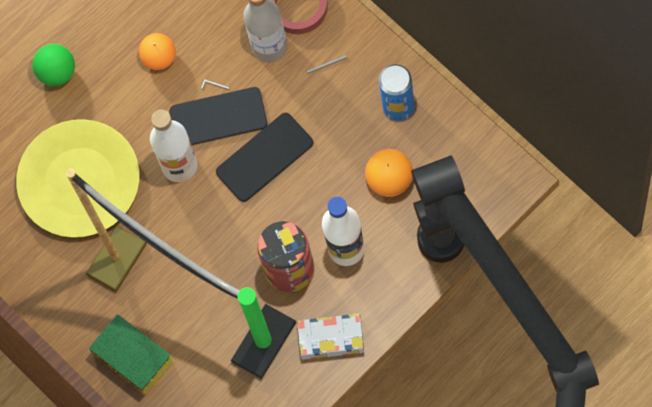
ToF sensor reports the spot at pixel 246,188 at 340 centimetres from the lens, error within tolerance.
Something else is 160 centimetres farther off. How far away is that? 500 centimetres
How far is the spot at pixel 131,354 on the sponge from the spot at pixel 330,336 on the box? 27 centimetres
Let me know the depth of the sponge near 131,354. 331 centimetres
